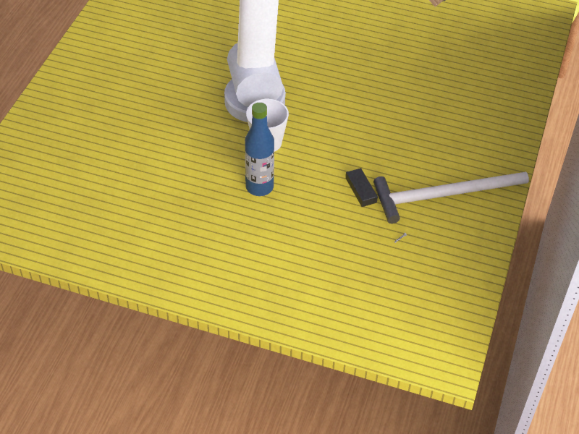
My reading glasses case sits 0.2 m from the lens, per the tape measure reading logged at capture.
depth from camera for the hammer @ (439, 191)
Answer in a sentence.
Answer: The hammer @ (439, 191) has a depth from the camera of 2.3 m.
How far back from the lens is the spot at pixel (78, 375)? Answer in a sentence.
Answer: The depth at the spot at pixel (78, 375) is 3 m.
